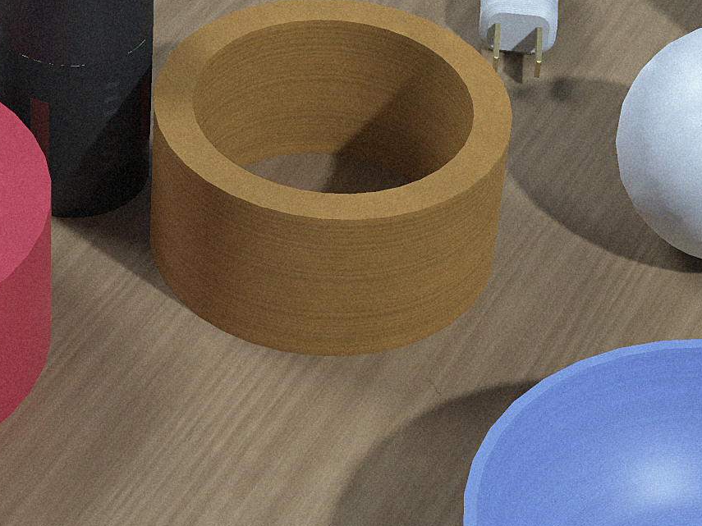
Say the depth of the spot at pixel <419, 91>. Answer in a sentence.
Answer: Seen from the camera, the spot at pixel <419, 91> lies at a depth of 30.4 inches.
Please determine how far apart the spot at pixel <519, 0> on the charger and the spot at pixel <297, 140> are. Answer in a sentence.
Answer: The straight-line distance between the spot at pixel <519, 0> on the charger and the spot at pixel <297, 140> is 3.4 inches.
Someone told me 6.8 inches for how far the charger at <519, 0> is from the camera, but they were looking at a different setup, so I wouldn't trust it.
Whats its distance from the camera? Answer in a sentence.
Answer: The range from the camera to the charger at <519, 0> is 32.8 inches.
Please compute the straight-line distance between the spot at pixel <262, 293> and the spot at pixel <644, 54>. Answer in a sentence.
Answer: Going straight from the spot at pixel <262, 293> to the spot at pixel <644, 54> covers 7.2 inches.
